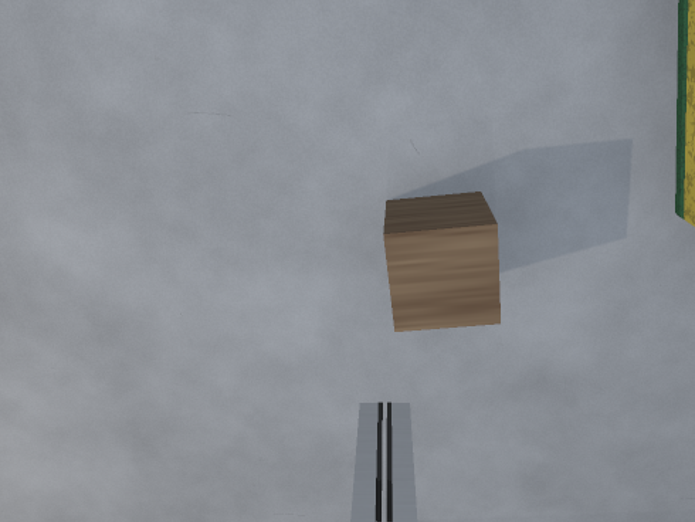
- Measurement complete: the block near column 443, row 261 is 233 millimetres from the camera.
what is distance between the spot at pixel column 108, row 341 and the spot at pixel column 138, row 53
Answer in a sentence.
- Measured in 3D, the distance from the spot at pixel column 108, row 341 to the spot at pixel column 138, row 53 is 172 millimetres.
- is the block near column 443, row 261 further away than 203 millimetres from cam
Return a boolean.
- True
